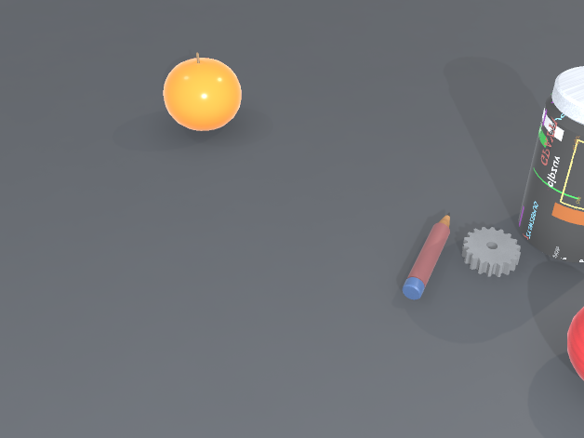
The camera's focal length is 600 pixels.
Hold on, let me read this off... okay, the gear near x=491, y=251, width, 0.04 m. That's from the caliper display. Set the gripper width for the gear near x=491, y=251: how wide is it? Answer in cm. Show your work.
Actual size = 4.0 cm (given)
There's nothing to calculate: the width is 4.0 cm.
